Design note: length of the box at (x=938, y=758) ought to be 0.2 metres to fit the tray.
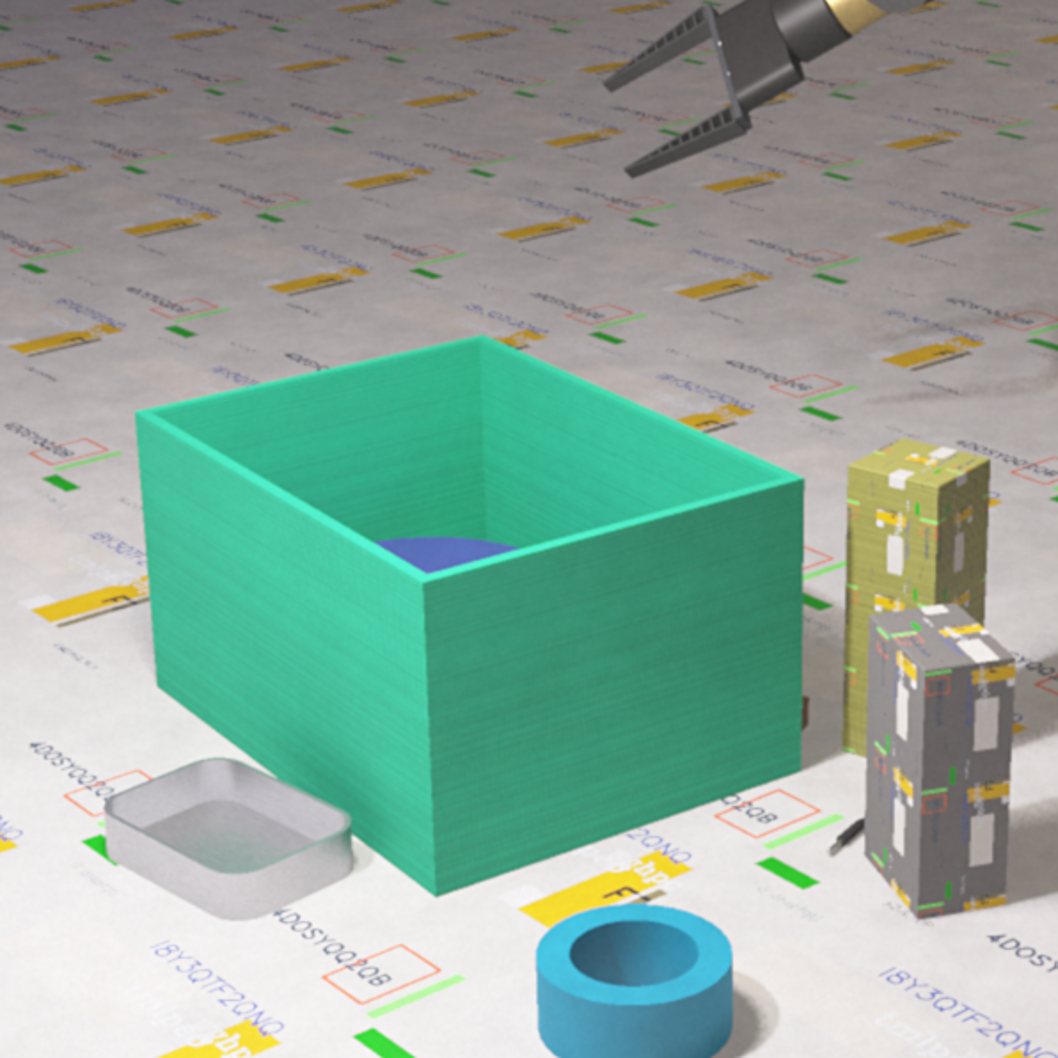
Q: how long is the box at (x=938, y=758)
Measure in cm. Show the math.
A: Distance ≈ 173.5 cm
Edge pixels: (936, 917), (942, 606)
Apparent span = √((942 - 936)² + (917 - 606)²) = 311 px
Focal length ≈ 2750 px
Actual span = distance × apparent span / focal length = 173.5 × 311 / 2750 = 19.6 cm
